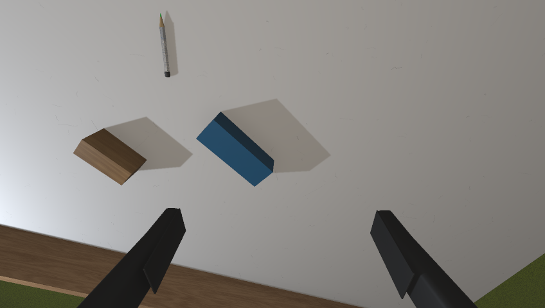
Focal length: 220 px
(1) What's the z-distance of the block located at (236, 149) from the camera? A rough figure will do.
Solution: That's 38 cm.
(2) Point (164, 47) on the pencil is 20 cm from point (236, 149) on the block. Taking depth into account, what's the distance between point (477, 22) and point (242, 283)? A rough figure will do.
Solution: Straight line: 77 cm.
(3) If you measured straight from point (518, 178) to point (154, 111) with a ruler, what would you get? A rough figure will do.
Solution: It comes to 72 cm.
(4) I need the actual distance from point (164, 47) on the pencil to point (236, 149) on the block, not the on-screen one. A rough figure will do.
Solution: 20 cm
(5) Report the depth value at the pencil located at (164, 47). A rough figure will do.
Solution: The depth is 35 cm.
